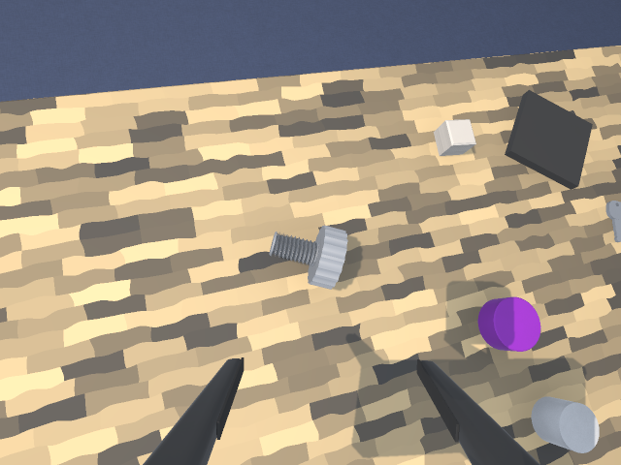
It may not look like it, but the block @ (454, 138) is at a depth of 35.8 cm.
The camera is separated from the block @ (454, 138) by 35.8 cm.
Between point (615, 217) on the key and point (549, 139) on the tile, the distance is 10.5 cm.
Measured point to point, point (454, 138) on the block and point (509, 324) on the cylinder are 17.1 cm apart.
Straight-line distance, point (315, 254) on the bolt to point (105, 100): 22 cm.
